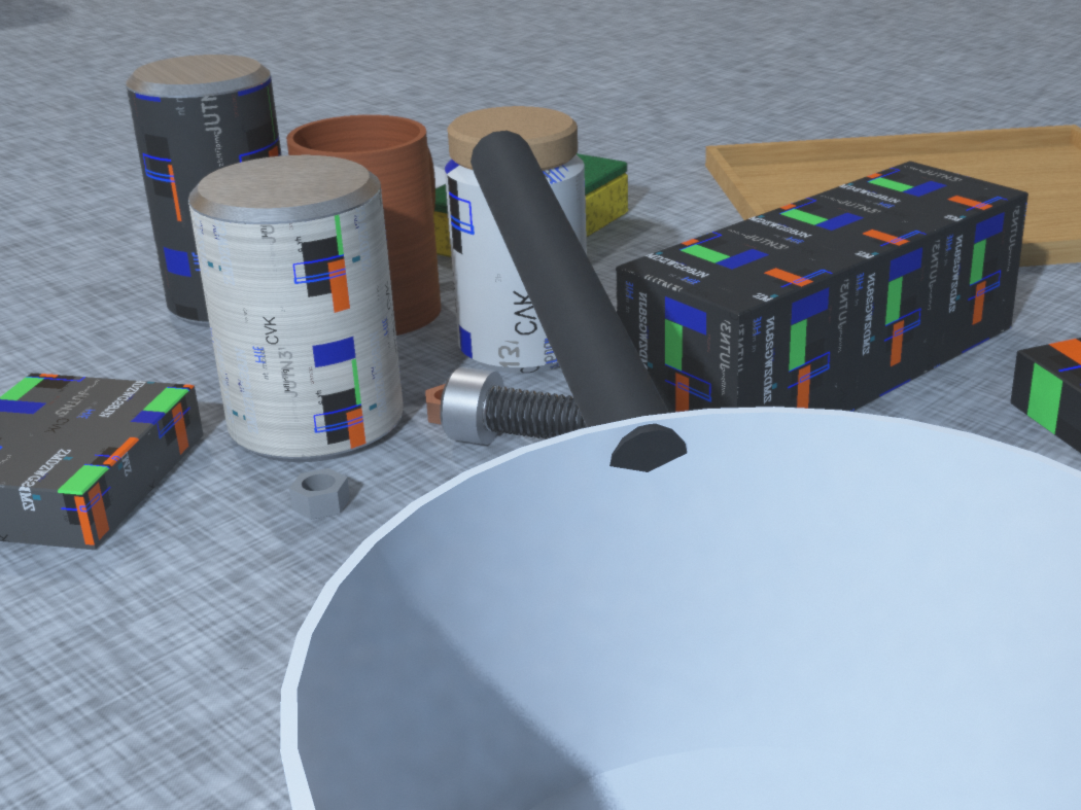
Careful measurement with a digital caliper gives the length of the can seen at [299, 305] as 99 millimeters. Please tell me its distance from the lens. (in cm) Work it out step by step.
Physical size = 9.9 cm (as stated)
Endpoints: (279, 156), (322, 460)
Size in the image = √((322 - 279)² + (460 - 156)²) = 307 px
Focal length ≈ 1370 px
Distance = focal length × physical size / size in the image = 1370 × 9.9 / 307 = 44.2 cm
